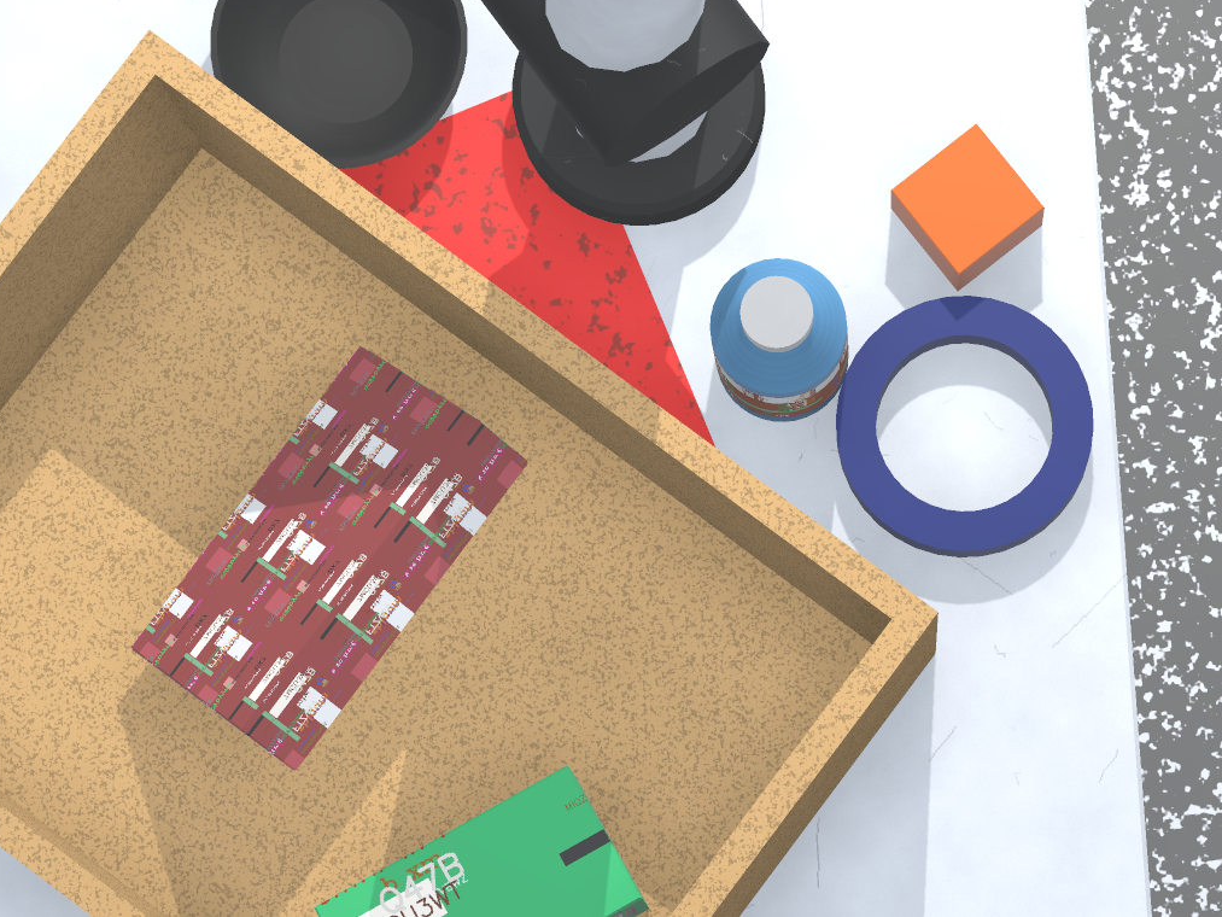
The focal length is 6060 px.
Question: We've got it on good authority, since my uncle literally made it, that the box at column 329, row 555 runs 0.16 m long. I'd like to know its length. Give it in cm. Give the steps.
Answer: Physical span ≈ 16.0 cm (your figure)
There's nothing to calculate: the length is 16.0 cm.
